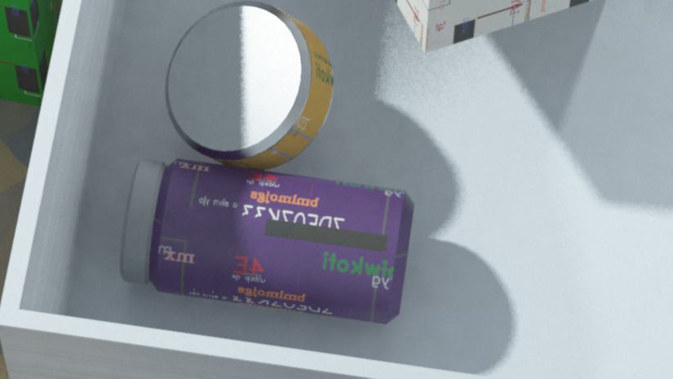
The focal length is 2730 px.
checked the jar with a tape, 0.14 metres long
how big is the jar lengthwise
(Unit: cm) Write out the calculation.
Physical span ≈ 14.0 cm (your figure)
So the length is 14.0 cm.
